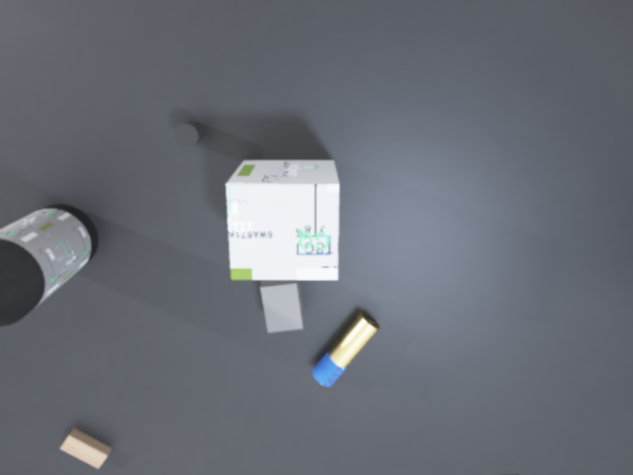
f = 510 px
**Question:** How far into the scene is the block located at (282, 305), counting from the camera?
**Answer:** Roughly 0.407 m from the viewpoint.

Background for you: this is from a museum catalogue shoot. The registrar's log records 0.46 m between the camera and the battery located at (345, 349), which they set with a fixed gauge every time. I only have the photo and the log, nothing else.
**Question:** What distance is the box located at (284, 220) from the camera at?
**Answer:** Depth: 0.345 m.

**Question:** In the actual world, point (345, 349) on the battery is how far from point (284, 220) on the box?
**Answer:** Straight line: 0.168 m.

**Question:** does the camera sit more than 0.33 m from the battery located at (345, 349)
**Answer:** yes

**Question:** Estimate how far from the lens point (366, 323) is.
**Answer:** 0.452 m.

